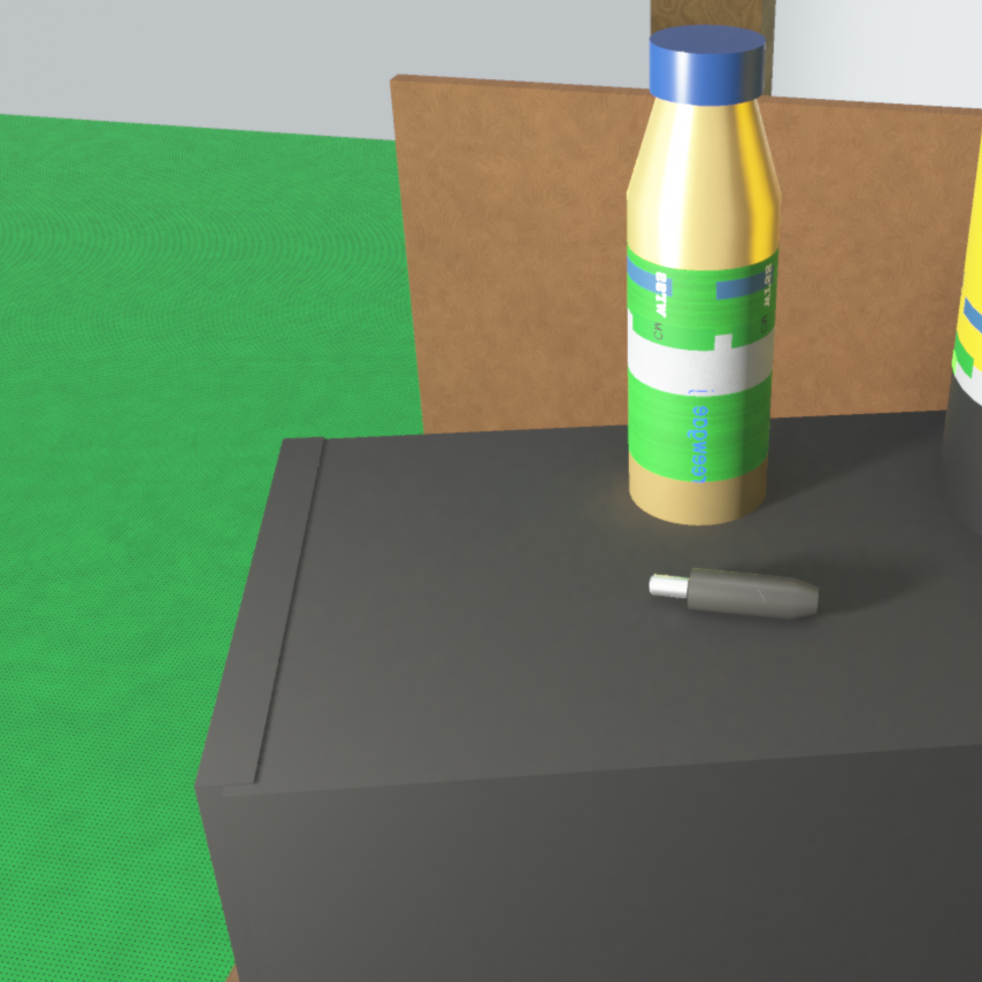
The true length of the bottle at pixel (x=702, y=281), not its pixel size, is 14 centimetres.
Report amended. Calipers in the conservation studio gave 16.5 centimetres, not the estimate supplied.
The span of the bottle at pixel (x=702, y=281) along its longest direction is 16.5 centimetres.
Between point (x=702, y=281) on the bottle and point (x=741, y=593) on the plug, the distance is 9.9 centimetres.
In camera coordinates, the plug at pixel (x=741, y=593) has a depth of 43.4 centimetres.
